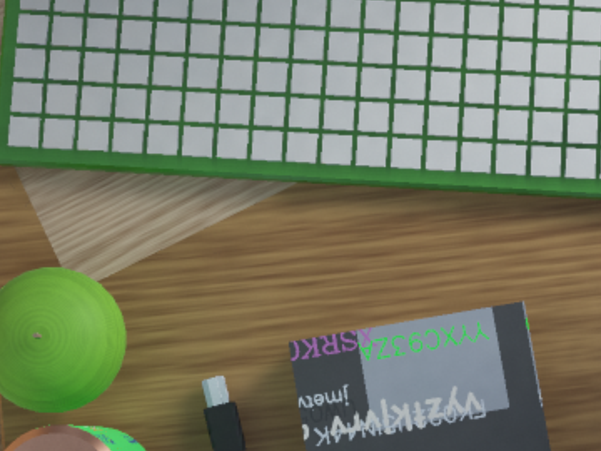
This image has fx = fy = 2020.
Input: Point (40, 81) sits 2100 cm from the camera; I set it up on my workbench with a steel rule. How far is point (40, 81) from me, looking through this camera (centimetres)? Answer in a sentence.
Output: 2100 cm can't be right. It looks like about 112 cm.
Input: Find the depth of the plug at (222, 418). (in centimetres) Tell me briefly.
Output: Around 109.4 cm.
